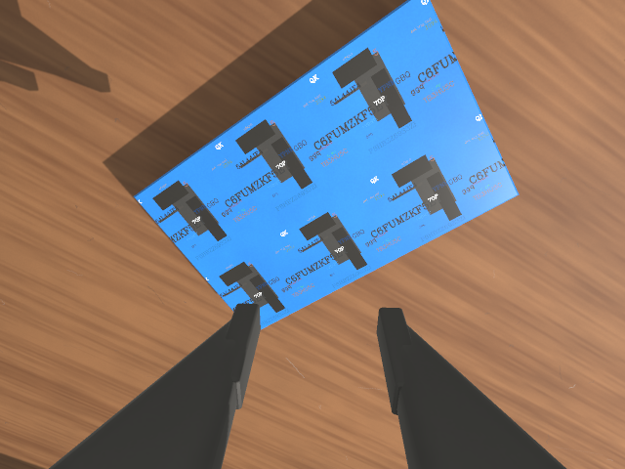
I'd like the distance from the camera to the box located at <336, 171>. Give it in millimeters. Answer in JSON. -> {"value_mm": 177}
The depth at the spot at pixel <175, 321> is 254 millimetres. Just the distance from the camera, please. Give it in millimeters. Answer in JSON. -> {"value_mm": 254}
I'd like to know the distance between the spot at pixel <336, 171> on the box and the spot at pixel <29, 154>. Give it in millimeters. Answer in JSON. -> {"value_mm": 174}
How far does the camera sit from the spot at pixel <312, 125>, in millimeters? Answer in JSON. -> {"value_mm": 169}
